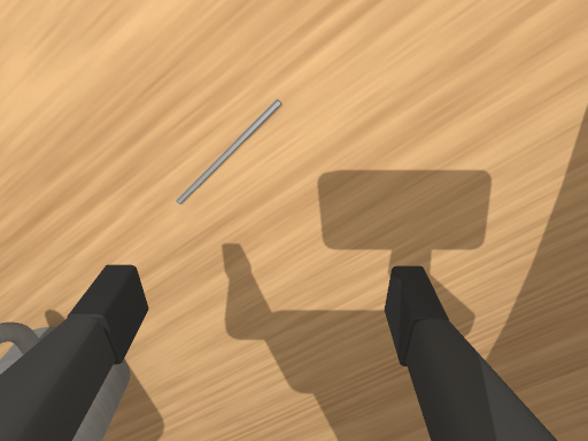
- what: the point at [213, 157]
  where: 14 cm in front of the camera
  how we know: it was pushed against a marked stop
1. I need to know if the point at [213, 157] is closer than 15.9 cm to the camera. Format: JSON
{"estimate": true}
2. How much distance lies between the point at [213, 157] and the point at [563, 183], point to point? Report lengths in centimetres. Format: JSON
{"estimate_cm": 14.7}
